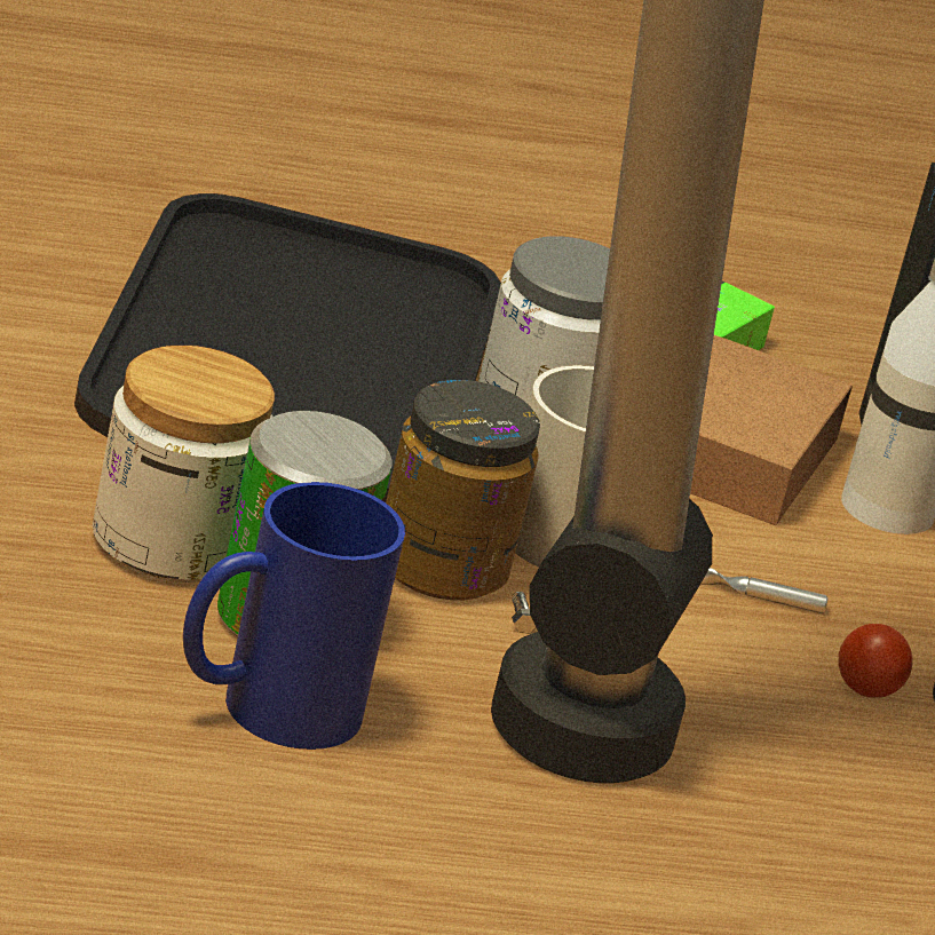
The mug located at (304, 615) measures 0.1 meters across.
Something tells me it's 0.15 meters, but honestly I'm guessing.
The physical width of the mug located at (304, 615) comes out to 0.1 meters.
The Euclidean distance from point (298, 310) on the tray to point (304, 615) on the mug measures 0.46 meters.
